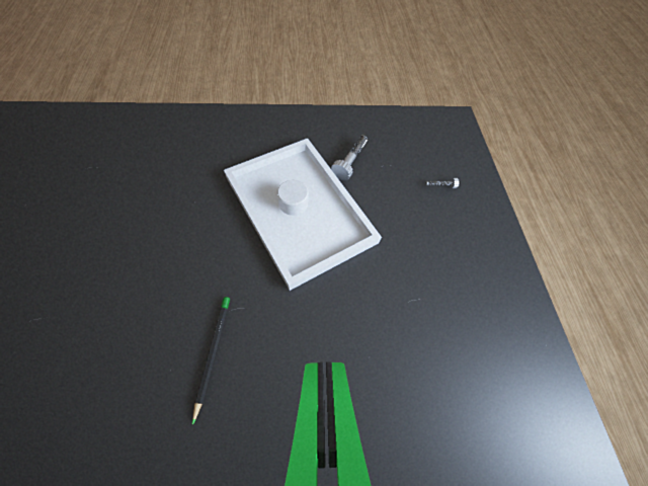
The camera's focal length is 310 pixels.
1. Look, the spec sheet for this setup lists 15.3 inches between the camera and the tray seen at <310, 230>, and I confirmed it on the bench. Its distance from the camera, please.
Depth: 15.3 inches.
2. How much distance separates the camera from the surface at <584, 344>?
47.2 inches.
